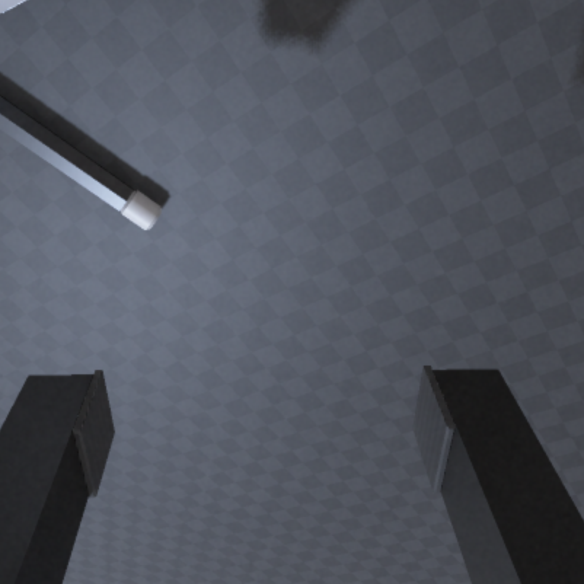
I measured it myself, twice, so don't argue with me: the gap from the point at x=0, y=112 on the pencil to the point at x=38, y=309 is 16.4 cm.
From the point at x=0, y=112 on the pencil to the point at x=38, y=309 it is 16.4 cm.
